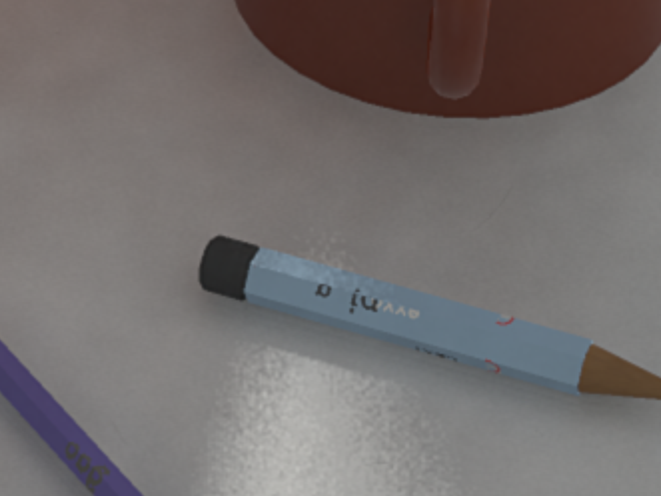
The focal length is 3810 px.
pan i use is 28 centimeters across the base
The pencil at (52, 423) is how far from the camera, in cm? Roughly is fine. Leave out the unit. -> 65
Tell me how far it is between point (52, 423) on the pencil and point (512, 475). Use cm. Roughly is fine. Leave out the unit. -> 8
